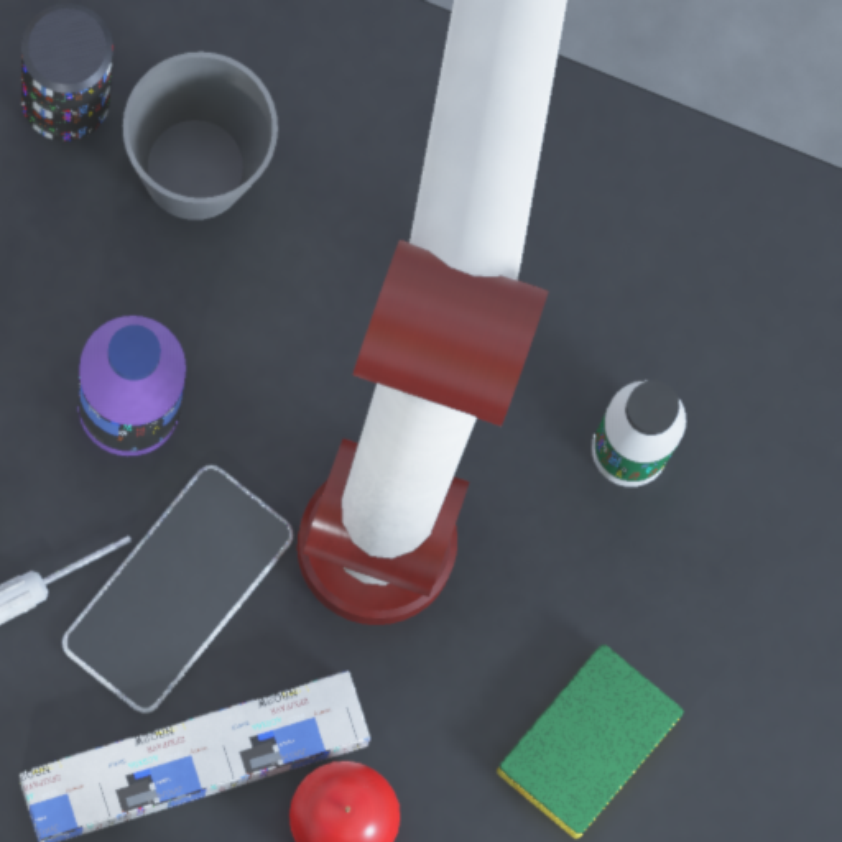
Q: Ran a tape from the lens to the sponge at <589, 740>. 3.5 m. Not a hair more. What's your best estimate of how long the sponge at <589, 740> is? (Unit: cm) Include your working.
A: Depth ≈ 350.0 cm (as stated)
Endpoints: (535, 805), (644, 676)
Size in the image = √((644 − 535)² + (805 − 676)²) = 169 px
Focal length ≈ 6390 px
Physical size = depth × size in the image / focal length = 350.0 × 169 / 6390 = 9.3 cm
